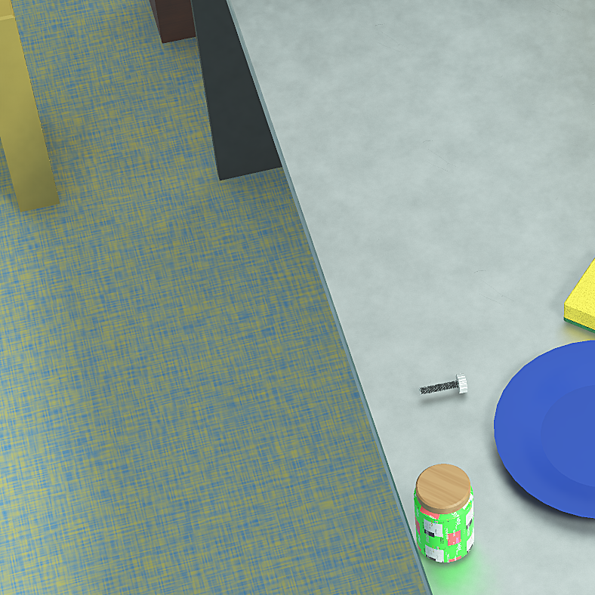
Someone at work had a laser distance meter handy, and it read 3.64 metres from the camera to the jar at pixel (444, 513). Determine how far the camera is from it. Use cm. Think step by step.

Distance: about 364.0 cm (your figure)
Answer: 364.0 cm
